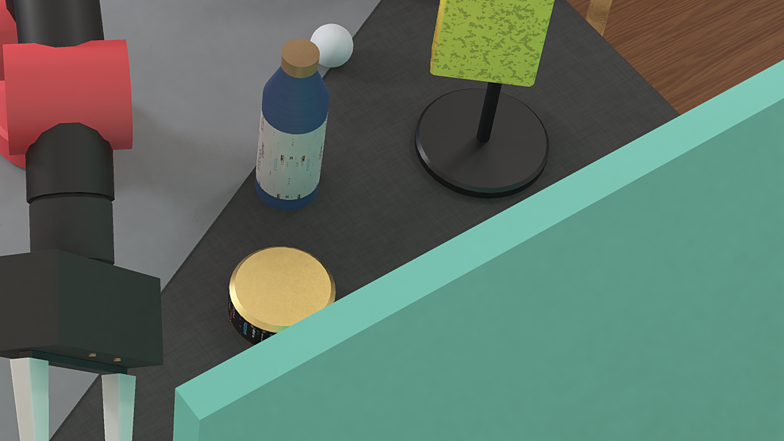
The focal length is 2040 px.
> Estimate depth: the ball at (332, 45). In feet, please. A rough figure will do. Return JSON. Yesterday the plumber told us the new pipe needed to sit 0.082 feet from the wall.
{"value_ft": 6}
